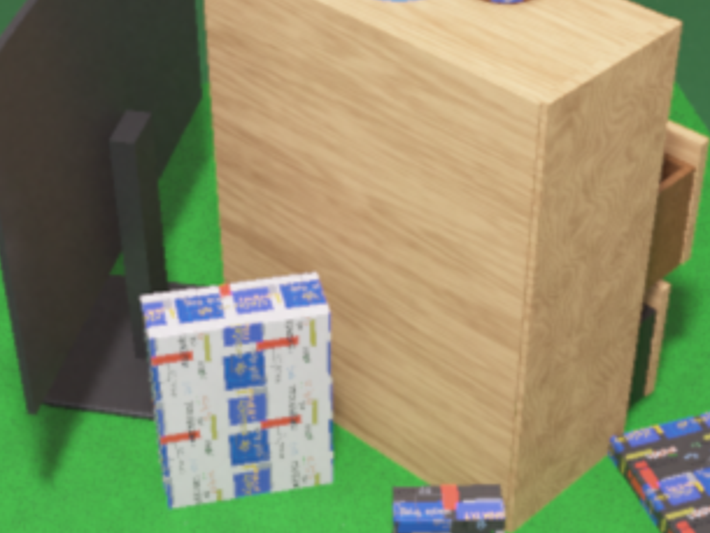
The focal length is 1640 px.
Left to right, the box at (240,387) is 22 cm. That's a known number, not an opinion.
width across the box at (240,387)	22 cm
